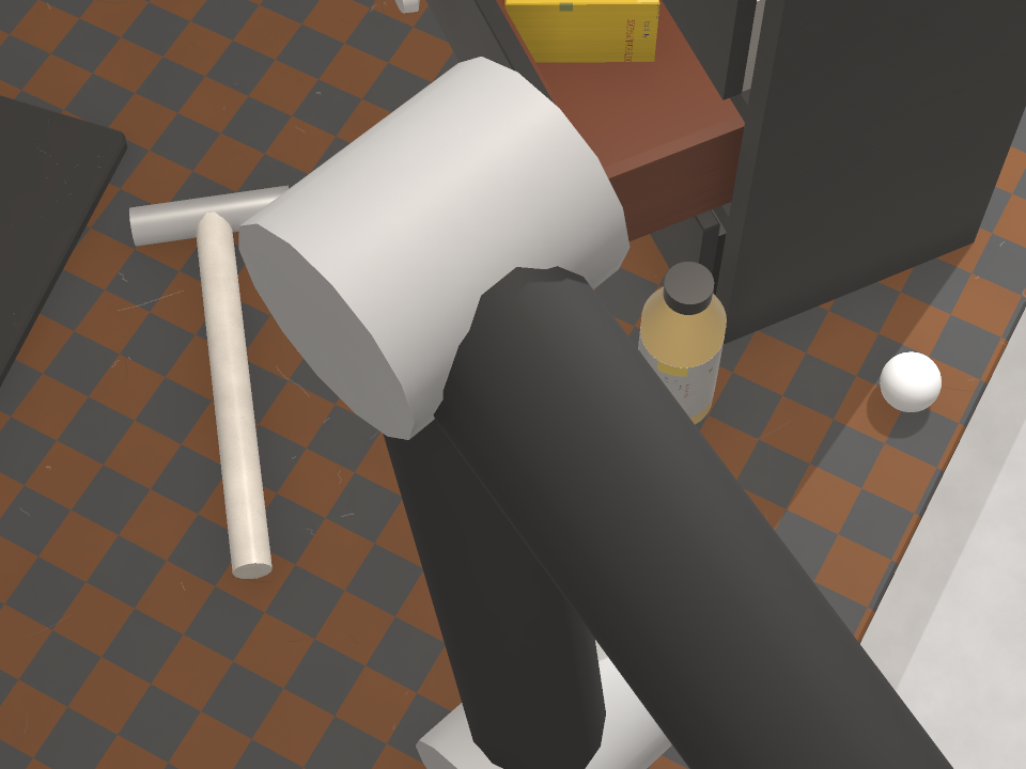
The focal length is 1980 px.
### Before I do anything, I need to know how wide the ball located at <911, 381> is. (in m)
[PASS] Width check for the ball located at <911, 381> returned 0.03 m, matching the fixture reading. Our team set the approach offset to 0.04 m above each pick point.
0.03 m.

